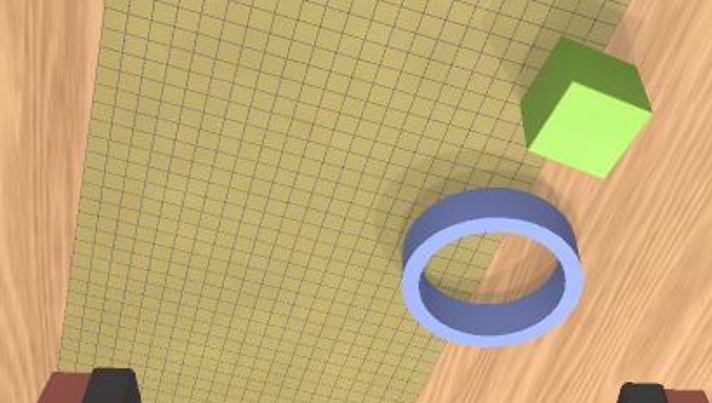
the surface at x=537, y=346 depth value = 53 cm
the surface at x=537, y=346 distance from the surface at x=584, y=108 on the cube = 20 cm
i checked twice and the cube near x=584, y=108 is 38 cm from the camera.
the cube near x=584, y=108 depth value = 38 cm
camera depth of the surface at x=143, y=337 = 55 cm
